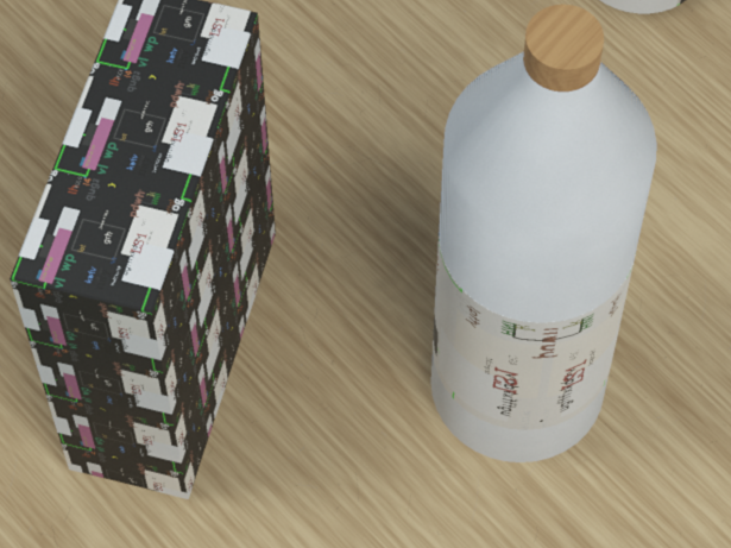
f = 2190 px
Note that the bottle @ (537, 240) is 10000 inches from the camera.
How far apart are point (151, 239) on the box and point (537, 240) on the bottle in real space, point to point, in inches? 6.4 inches
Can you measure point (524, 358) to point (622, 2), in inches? 11.6 inches
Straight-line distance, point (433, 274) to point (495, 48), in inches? 5.7 inches
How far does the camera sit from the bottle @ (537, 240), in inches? About 35 inches, going by the photo. Is 10000 inches a typo?
